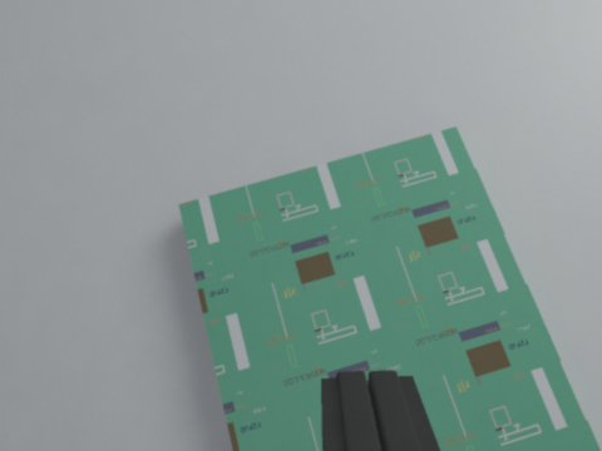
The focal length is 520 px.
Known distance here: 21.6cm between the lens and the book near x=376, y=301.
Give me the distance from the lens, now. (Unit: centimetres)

21.6 centimetres

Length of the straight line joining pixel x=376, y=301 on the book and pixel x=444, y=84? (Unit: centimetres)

12.1 centimetres

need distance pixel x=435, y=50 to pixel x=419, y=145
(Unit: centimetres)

6.4 centimetres

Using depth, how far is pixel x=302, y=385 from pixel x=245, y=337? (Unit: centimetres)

3.1 centimetres

